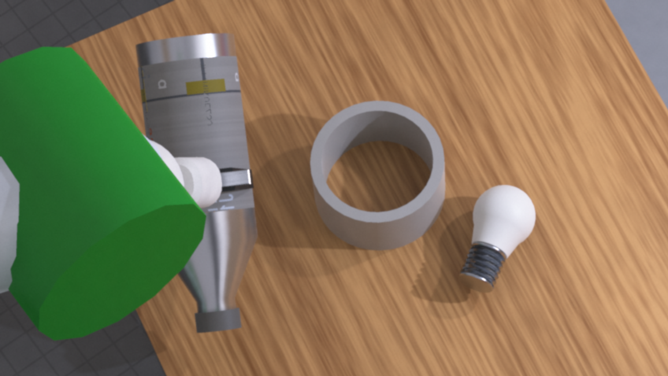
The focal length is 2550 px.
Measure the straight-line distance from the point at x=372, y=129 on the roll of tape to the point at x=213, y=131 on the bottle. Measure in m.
0.15 meters or so.
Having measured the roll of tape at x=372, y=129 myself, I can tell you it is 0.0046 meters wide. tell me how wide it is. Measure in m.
I think there's been a mix-up: it looks like 0.09 meters, not 0.0046 meters.
